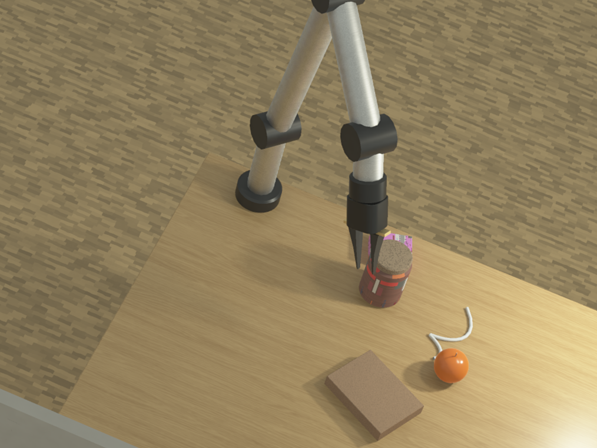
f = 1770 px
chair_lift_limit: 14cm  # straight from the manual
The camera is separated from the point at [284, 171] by 432cm.
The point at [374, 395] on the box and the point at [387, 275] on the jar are 23cm apart.
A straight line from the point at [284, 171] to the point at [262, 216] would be 95cm long.
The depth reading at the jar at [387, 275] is 322cm.
